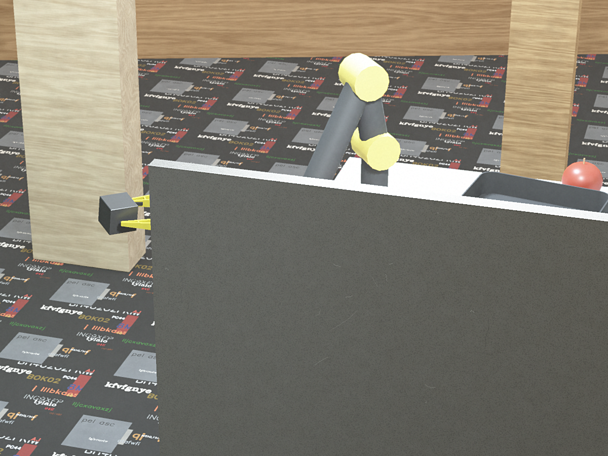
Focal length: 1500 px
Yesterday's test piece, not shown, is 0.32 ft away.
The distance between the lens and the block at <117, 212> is 7.1 ft.
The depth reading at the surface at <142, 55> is 18.4 ft.
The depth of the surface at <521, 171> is 12.4 ft.
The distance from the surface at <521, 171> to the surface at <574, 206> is 4.4 ft.
